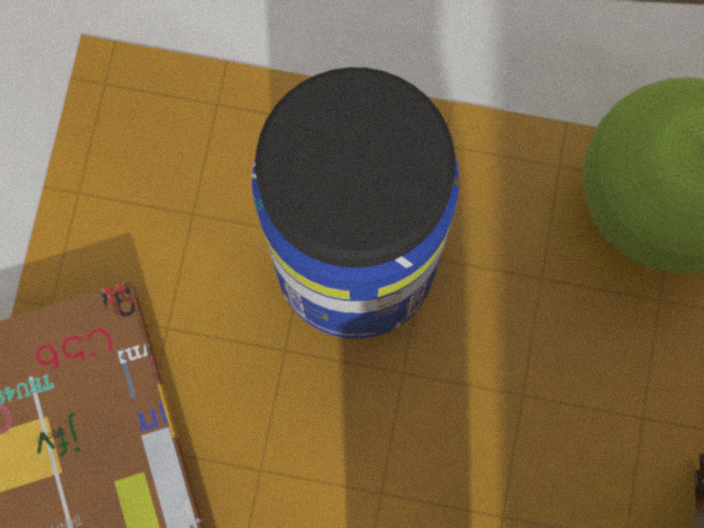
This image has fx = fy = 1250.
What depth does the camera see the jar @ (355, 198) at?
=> Maybe 13.4 inches.
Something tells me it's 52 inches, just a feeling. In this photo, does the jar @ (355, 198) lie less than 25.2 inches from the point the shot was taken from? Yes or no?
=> yes
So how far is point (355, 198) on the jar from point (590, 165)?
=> They're about 5.2 inches apart.
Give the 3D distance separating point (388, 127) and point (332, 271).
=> About 1.7 inches.
